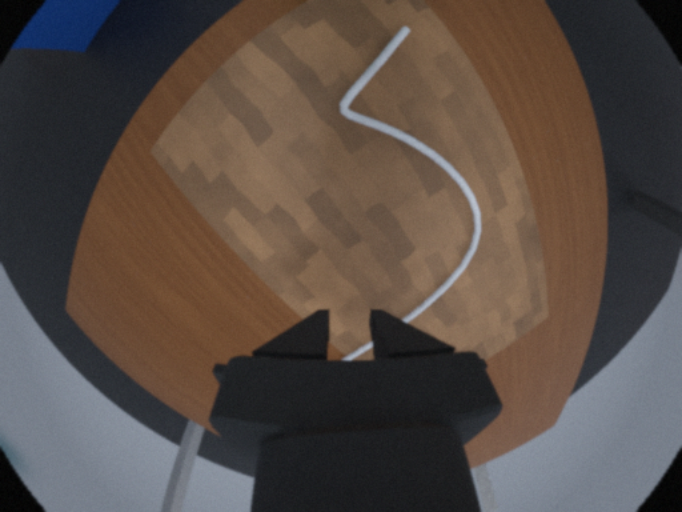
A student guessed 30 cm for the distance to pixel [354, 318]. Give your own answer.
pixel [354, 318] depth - 26.1 cm
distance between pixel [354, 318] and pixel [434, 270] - 10 cm
